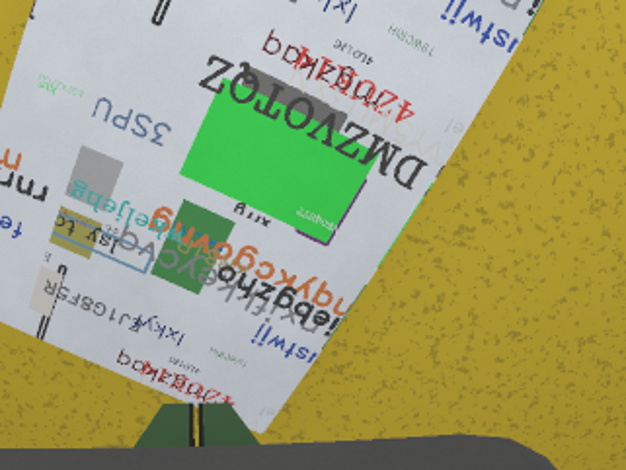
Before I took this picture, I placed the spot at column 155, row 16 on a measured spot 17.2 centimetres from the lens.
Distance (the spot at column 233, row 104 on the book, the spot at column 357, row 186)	4.5 centimetres
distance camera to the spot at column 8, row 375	23.7 centimetres
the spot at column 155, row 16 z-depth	17.2 centimetres
